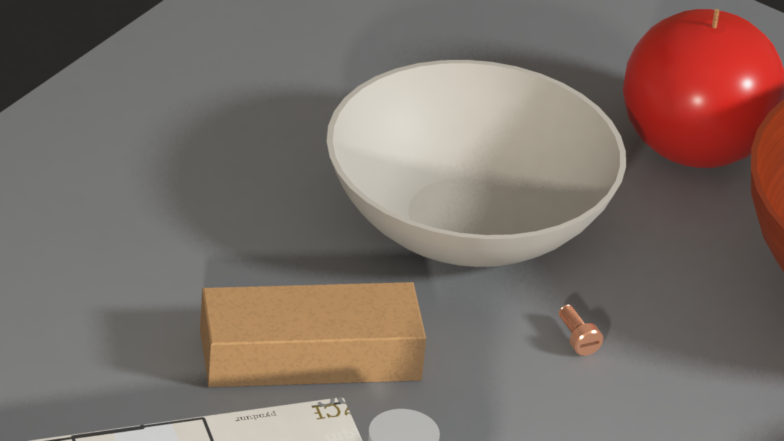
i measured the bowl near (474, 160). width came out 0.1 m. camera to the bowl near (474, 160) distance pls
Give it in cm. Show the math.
Actual size = 10.0 cm (as stated)
Edges: (328, 150), (623, 176)
Size in the image = sqrt((623 - 328)^2 + (176 - 150)^2) = 296 px
Focal length ≈ 3550 px
Distance from the camera = focal length * actual size / size in the image = 3550 * 10.0 / 296 = 119.9 cm
